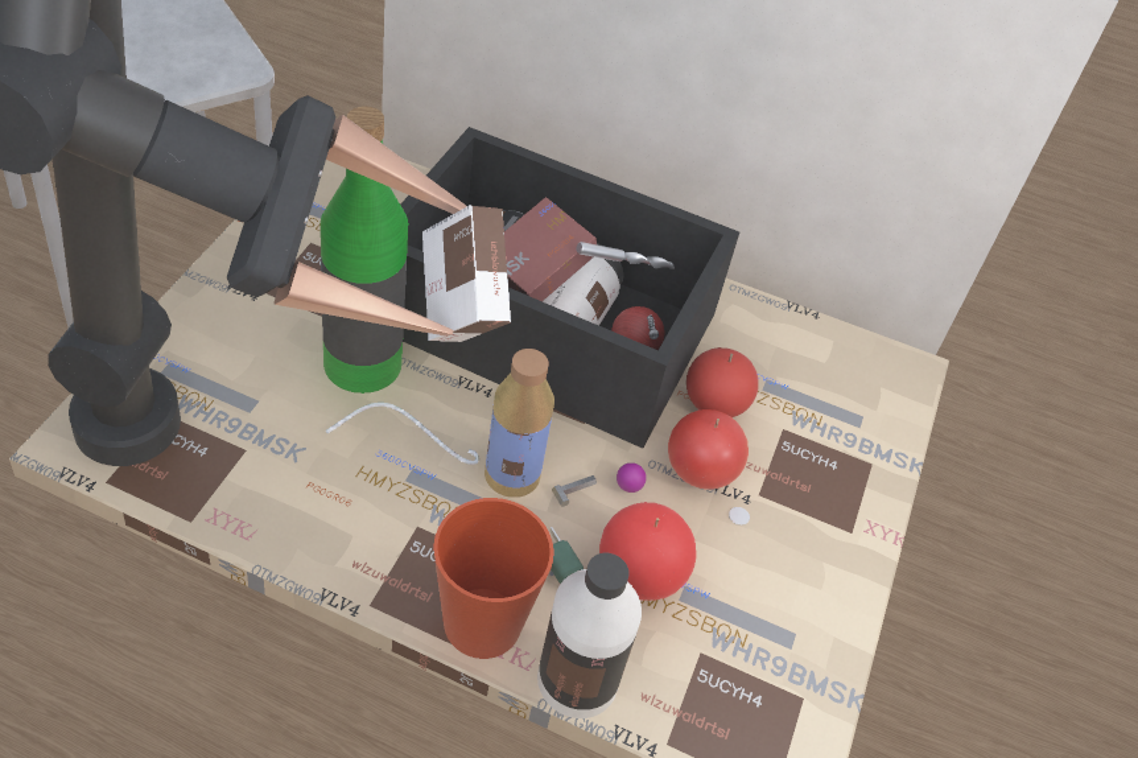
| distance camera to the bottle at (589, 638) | 88 cm |
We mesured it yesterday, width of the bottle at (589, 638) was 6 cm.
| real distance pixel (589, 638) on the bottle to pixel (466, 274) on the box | 28 cm |
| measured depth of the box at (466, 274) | 81 cm |
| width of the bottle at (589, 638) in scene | 6 cm |
